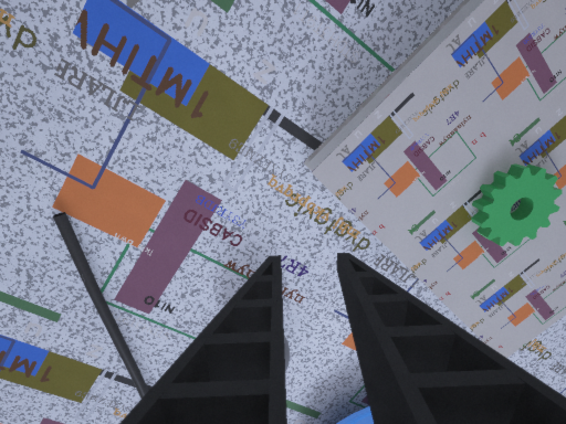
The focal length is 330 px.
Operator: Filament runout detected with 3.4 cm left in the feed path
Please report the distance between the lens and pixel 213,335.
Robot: 7.3 cm.
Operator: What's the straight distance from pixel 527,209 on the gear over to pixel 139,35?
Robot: 21.6 cm.
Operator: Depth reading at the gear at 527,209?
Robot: 17.7 cm.
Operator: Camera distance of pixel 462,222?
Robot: 18.2 cm.
